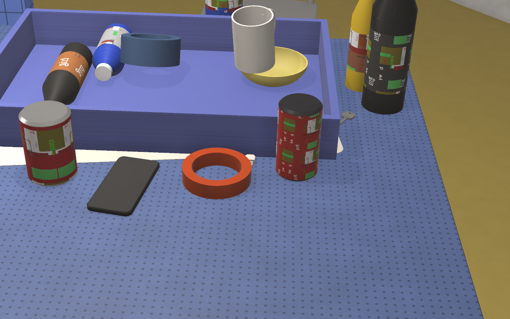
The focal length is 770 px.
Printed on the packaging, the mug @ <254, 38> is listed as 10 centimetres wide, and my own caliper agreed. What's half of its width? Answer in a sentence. That comes to 5 centimetres.
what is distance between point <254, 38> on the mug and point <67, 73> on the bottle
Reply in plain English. Straight-line distance, point <254, 38> on the mug to point <67, 73> on the bottle: 45.1 centimetres.
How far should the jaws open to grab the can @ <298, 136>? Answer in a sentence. The can @ <298, 136> measures 8.8 centimetres across.
